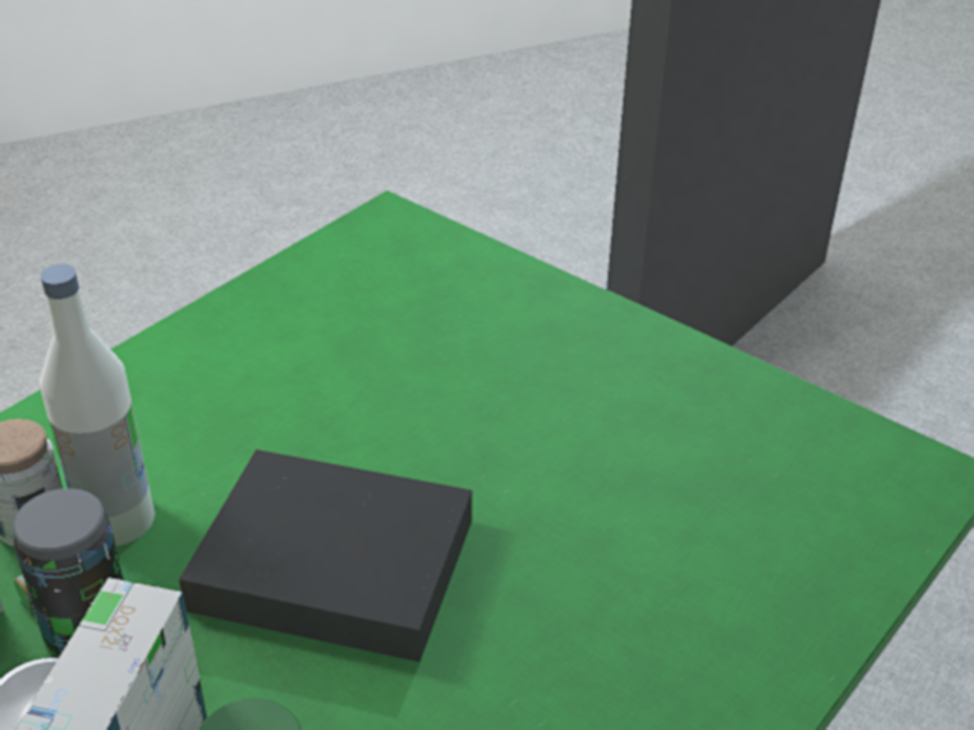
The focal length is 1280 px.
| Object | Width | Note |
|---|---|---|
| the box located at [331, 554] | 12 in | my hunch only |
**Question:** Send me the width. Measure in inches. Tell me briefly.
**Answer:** Around 9.3 in, I'd say.

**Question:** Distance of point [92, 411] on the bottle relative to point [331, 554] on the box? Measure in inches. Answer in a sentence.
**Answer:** I'd say 10 in.

